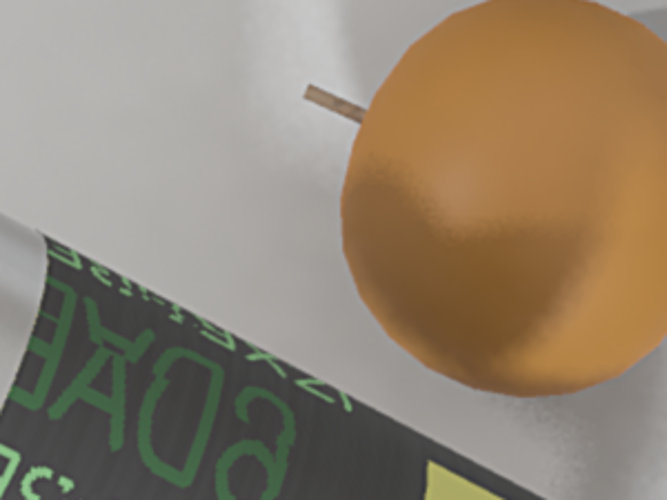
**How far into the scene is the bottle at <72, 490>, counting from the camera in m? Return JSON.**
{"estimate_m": 0.843}

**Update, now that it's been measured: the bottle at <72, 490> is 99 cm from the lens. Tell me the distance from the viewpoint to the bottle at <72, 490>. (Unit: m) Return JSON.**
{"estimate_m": 0.99}

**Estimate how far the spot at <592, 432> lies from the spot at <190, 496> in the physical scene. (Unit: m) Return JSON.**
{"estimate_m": 0.209}

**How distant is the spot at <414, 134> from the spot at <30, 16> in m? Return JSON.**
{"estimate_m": 0.101}

